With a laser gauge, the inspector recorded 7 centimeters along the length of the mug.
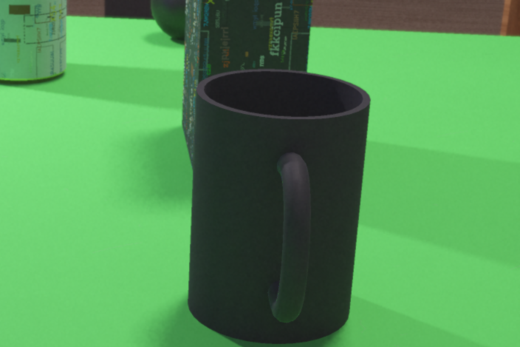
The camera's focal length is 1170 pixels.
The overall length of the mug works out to 7 centimeters.
